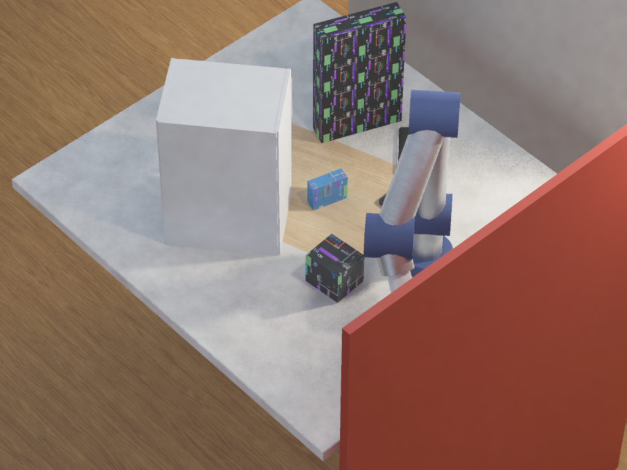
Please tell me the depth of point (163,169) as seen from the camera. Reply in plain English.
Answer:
Estimated at 14.6 feet.
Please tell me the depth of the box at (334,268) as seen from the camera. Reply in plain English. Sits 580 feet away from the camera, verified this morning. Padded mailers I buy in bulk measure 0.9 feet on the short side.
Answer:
It looks closer to 14.6 feet, so I'd double-check that 580 feet.
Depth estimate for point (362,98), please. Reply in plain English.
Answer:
Maybe 15.6 feet.
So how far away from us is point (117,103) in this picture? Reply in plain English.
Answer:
The camera is 19.8 feet from point (117,103).
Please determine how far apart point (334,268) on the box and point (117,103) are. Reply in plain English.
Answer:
5.7 feet or so.
